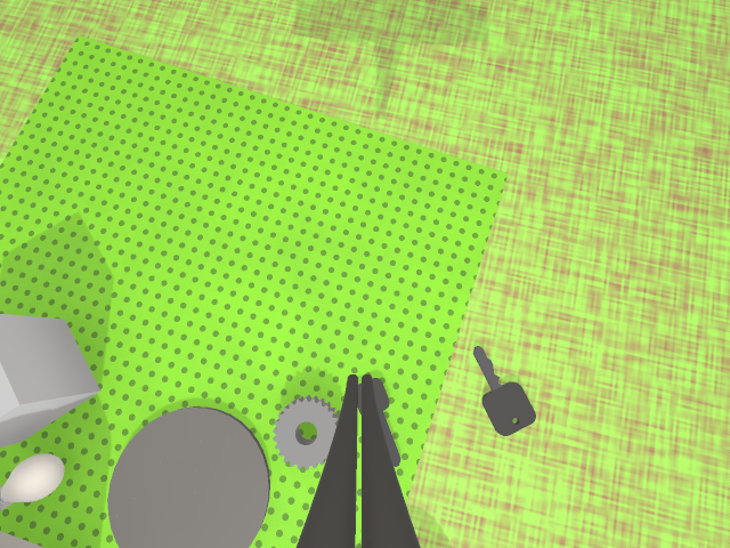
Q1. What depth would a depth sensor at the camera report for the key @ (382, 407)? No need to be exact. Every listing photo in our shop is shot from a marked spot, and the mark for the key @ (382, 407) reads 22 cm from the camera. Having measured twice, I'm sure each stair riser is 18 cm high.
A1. 22 cm

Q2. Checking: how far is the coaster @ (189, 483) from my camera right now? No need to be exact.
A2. About 21 cm

